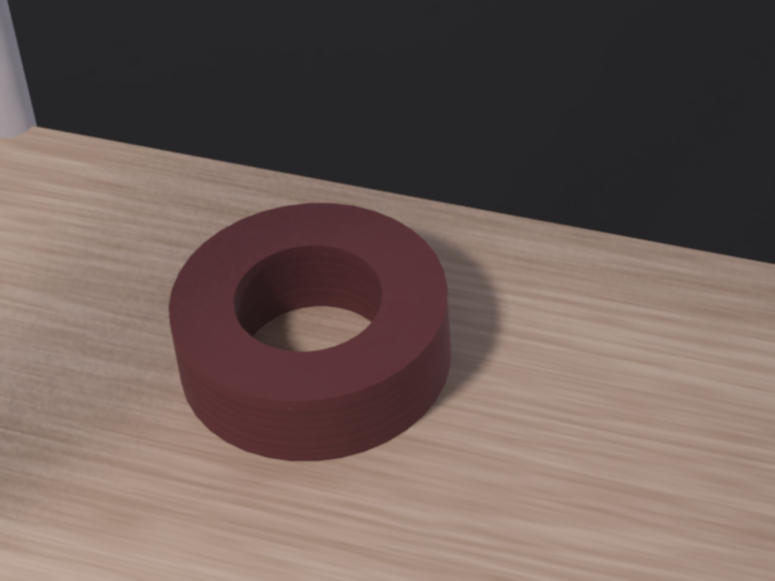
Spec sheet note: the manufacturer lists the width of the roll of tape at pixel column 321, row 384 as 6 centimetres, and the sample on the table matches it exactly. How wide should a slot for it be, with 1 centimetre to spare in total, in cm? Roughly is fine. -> 7 centimetres
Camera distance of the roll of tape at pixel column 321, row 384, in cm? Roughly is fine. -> ~43 centimetres
